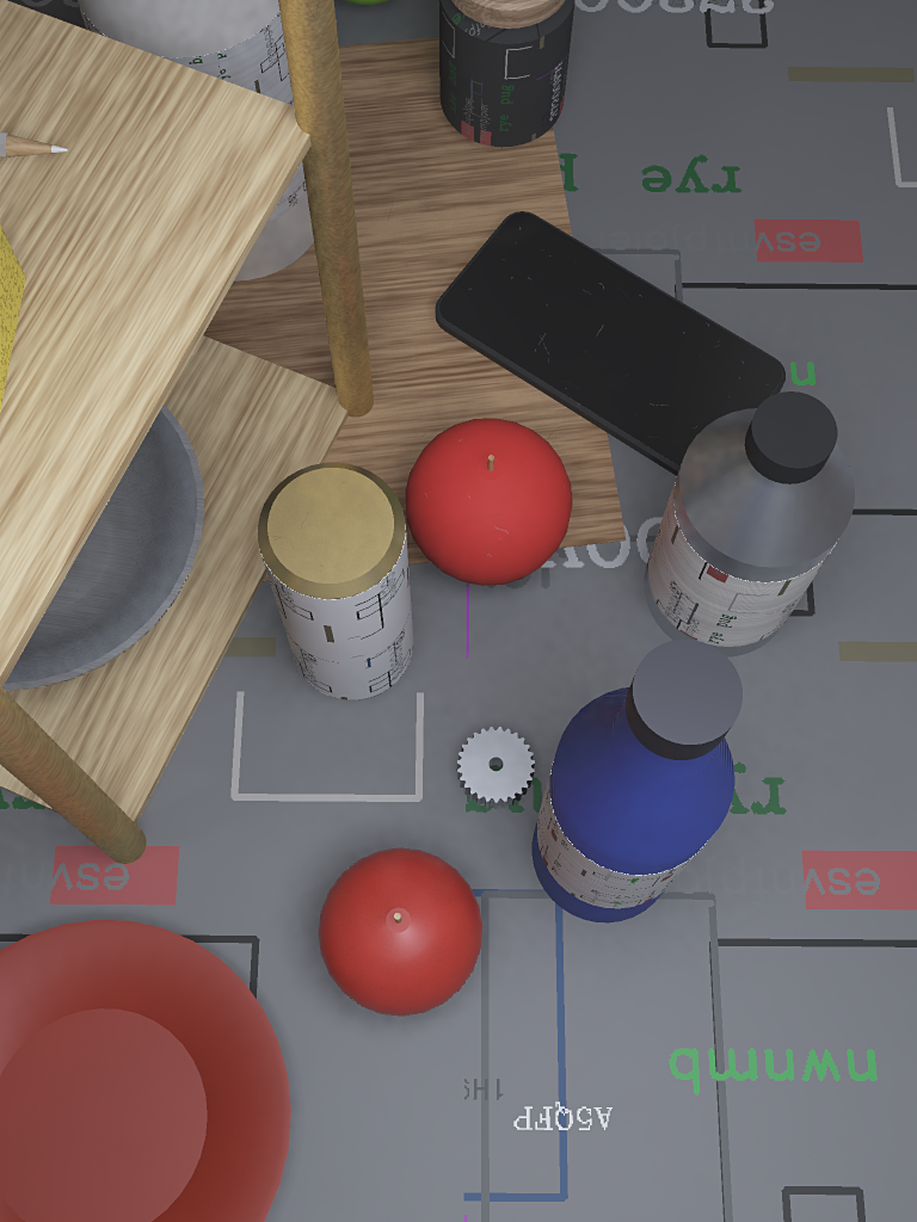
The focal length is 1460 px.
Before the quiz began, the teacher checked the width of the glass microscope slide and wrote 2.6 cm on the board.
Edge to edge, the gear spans 3 cm.
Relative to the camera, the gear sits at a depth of 61 cm.
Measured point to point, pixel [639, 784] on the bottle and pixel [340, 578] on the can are 14 cm apart.
